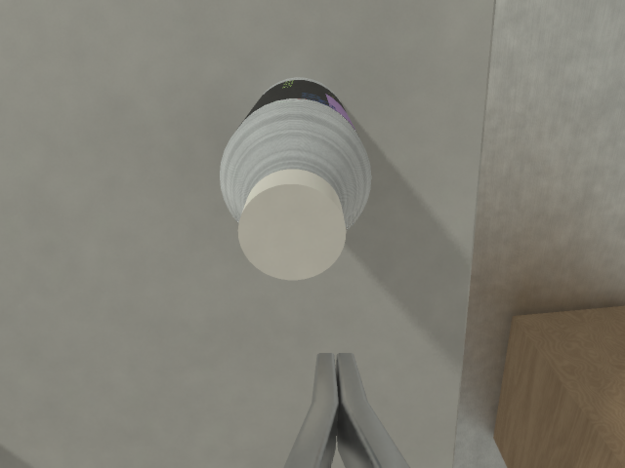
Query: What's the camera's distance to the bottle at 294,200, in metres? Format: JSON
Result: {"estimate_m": 0.105}
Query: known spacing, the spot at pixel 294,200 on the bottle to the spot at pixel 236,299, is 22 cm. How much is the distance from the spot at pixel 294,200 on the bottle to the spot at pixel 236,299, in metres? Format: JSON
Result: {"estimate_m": 0.22}
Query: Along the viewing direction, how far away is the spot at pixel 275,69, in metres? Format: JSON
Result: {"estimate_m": 0.24}
